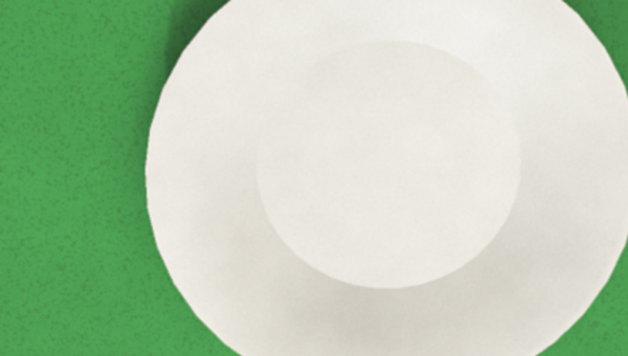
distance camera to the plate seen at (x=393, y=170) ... 35.2 cm
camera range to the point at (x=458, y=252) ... 36.3 cm
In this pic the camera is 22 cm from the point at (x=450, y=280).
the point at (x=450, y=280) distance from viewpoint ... 22 cm
